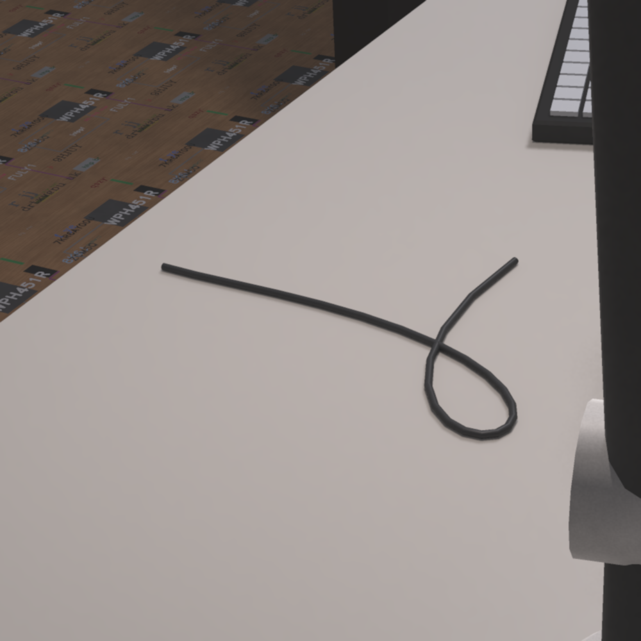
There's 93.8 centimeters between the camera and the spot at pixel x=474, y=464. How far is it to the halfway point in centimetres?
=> That comes to 46.9 centimeters.
